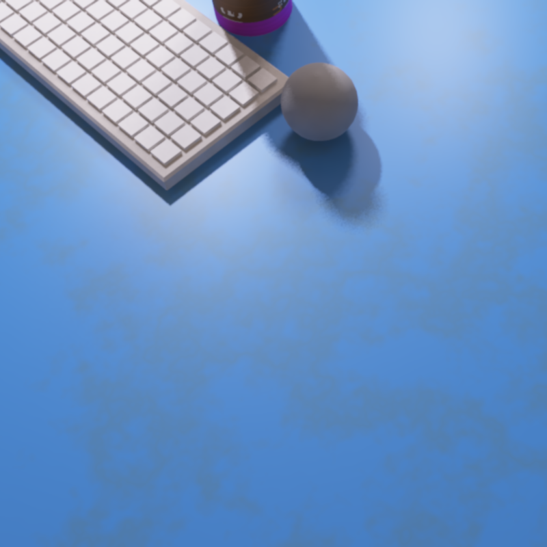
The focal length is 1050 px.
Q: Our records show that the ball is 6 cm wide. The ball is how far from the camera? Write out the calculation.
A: Physical size: about 6.0 cm (given)
Opposite edges: (280, 101), (357, 101)
Size in the image = 357 - 280 = 77 px
Distance = focal length * physical size / size in the image = 1050 * 6.0 / 77 = 81.8 cm
